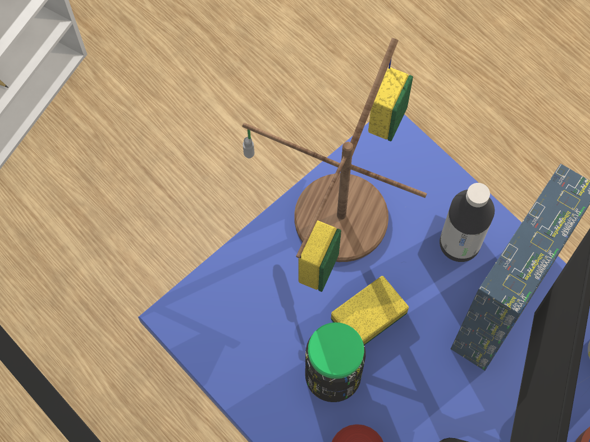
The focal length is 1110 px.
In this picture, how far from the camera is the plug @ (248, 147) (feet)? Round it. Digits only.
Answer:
5
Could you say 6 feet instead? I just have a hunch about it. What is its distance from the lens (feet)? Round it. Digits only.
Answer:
5
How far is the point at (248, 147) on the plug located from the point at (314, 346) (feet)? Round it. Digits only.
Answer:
1
